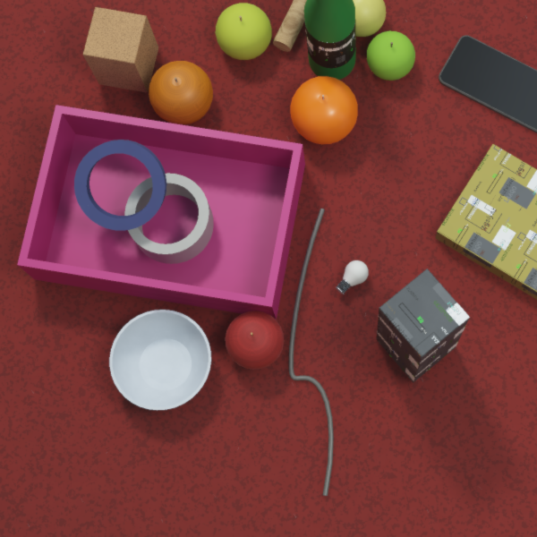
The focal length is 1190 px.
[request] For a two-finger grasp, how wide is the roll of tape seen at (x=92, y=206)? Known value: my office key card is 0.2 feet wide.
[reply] ~0.3 feet
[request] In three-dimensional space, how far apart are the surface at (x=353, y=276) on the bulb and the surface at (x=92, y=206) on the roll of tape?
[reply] ~1 foot
